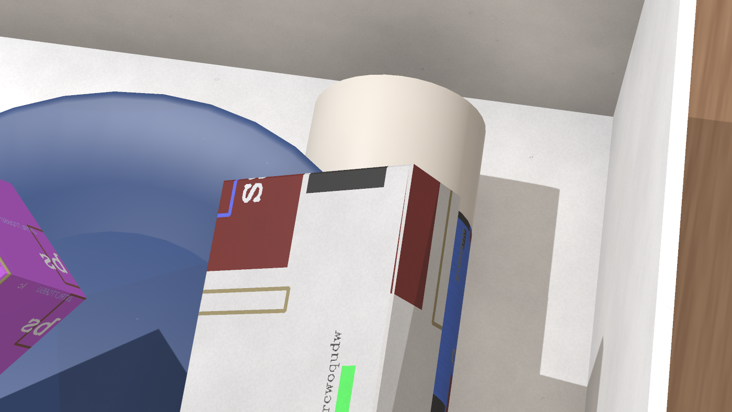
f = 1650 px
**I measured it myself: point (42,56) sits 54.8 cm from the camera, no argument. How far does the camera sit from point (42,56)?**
54.8 cm

